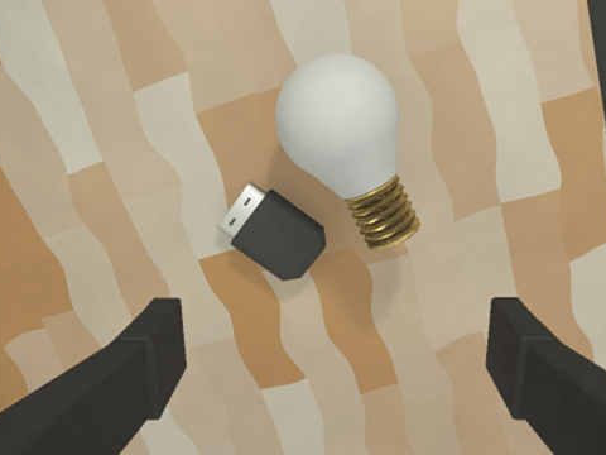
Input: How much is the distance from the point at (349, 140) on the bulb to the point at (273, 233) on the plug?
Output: 0.07m.
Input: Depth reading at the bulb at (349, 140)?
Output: 0.187m.
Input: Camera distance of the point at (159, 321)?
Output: 0.134m.
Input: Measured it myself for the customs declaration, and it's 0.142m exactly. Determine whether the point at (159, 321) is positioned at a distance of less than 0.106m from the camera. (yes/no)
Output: No.
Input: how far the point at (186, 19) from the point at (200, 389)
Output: 0.198m.
